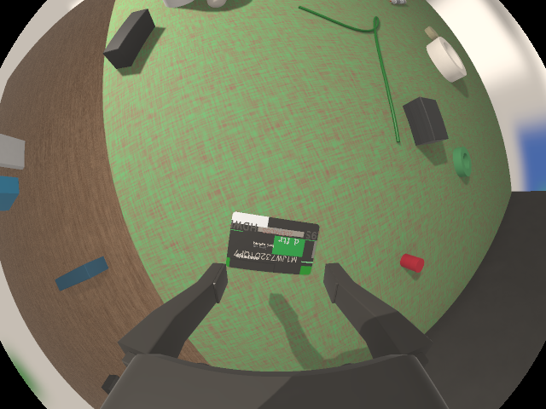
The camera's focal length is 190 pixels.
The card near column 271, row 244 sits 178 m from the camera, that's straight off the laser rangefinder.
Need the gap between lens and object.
I think there's been a mix-up: it looks like 178 millimetres, not 178 m.
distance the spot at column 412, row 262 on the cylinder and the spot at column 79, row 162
Approx. 1858 millimetres
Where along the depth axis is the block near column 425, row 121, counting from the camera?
Approx. 177 millimetres
